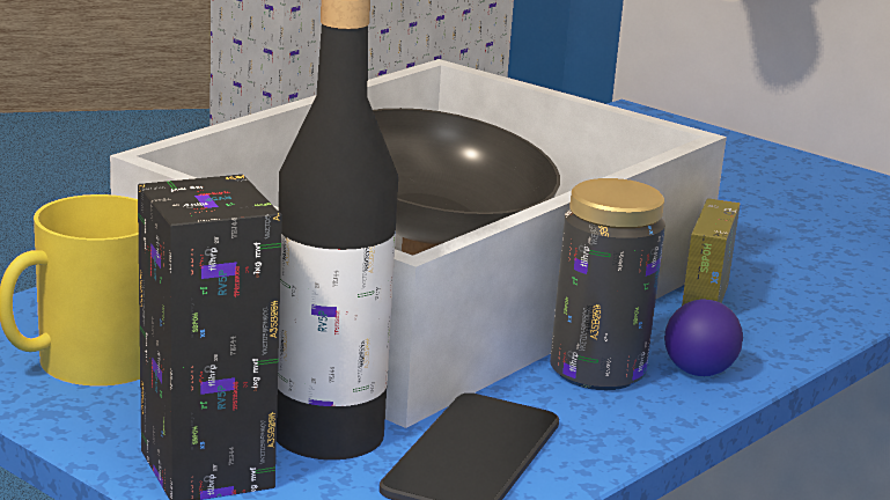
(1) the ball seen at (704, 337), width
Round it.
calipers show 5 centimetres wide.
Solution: 5 centimetres
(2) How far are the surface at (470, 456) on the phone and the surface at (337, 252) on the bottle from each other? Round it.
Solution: 15 centimetres
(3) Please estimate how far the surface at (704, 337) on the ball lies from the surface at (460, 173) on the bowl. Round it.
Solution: 27 centimetres
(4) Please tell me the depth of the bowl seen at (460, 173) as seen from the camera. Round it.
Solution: 132 centimetres
